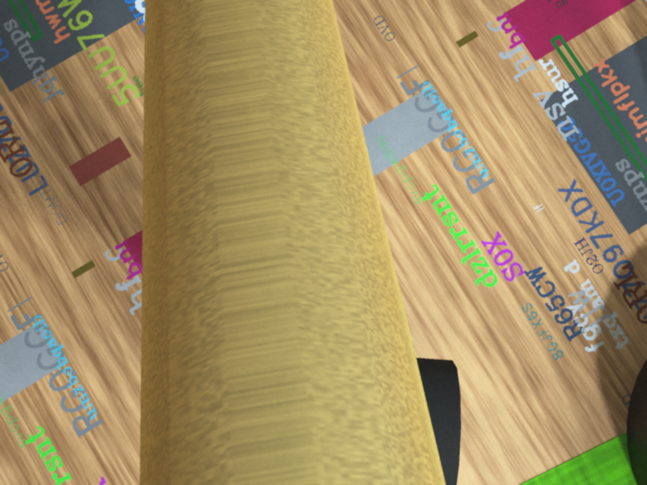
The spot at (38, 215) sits 0.552 m from the camera.
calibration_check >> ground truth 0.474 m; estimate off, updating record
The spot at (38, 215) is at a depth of 0.474 m.
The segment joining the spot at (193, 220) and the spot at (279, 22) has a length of 0.05 m.
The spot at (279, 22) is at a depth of 0.166 m.
